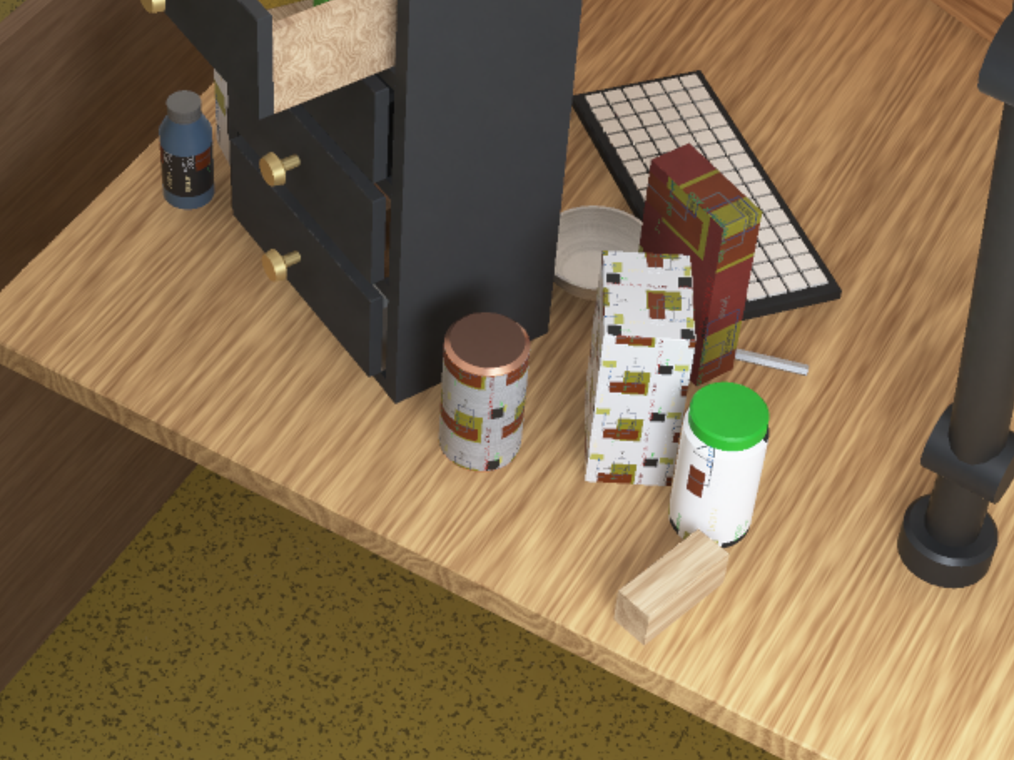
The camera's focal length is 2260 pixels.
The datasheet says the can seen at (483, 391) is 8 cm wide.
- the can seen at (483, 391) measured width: 8 cm.
